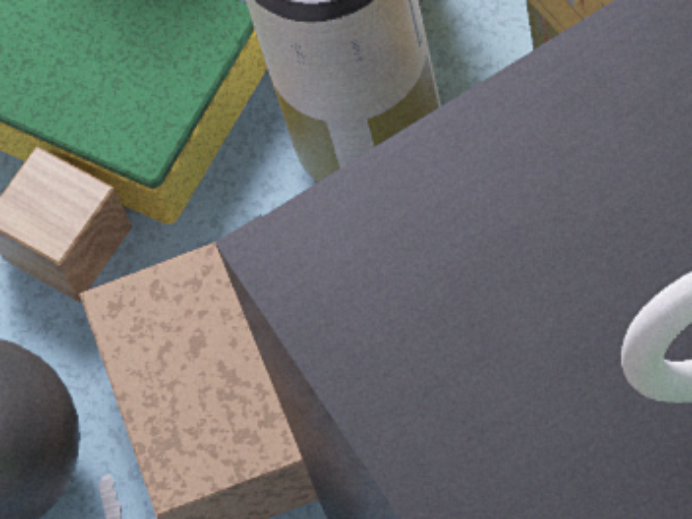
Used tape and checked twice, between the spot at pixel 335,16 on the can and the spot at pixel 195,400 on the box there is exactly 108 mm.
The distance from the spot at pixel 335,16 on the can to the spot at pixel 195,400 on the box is 108 mm.
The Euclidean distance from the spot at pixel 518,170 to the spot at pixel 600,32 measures 35 mm.
